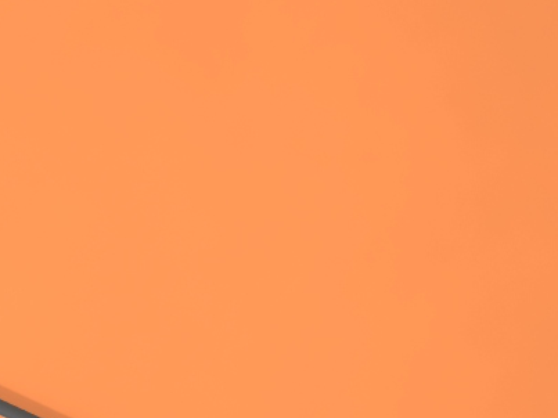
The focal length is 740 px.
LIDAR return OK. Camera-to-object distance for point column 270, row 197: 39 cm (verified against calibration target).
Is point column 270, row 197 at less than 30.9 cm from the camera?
No
